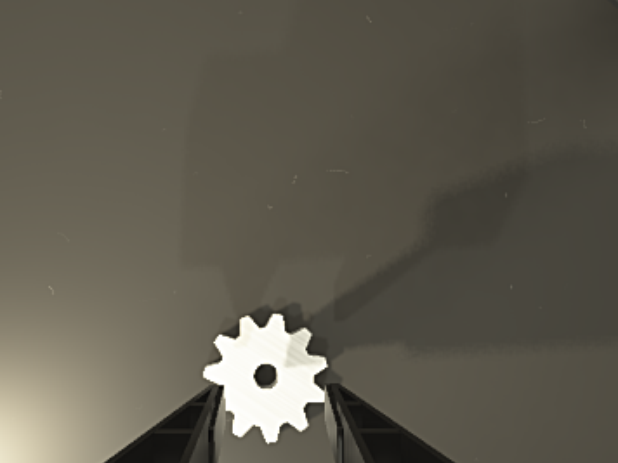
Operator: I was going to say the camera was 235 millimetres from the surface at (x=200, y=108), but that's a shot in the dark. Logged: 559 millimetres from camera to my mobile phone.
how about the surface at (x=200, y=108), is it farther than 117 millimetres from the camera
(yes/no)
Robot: yes
